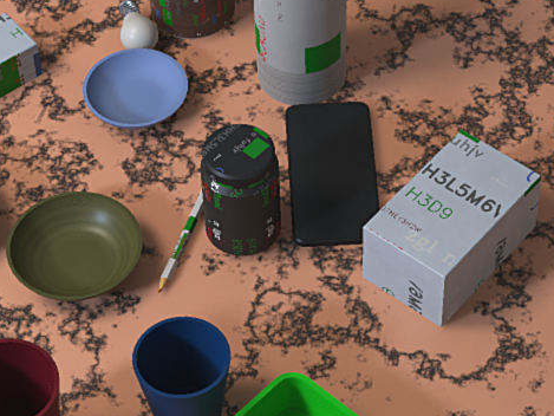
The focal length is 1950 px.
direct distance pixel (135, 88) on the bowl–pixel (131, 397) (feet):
1
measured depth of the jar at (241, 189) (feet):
5
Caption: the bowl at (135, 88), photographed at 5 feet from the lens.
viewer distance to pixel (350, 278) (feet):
5
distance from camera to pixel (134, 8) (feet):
5
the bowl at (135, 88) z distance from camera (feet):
5
